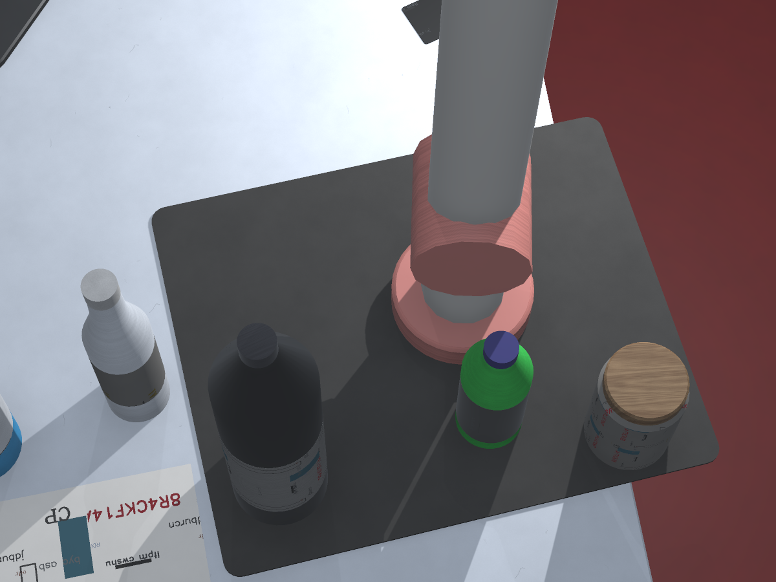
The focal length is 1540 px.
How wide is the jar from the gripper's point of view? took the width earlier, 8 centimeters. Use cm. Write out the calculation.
True span = 8.0 cm, as given
No estimate is needed, so the answer is 8.0 cm.
